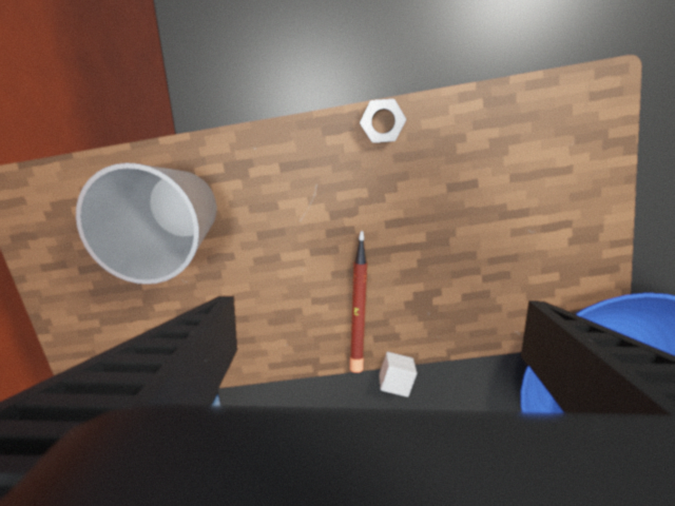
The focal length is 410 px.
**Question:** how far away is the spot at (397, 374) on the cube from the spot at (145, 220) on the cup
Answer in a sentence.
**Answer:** My estimate is 0.275 m.

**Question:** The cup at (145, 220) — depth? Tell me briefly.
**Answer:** Approximately 0.367 m.

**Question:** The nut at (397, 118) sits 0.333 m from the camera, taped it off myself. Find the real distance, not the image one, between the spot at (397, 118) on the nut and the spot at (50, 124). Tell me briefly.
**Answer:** Straight line: 0.65 m.

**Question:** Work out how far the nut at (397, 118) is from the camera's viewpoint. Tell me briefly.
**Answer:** 0.333 m, going by the figure you gave.

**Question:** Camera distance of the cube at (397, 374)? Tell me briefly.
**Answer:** 0.393 m from the camera.

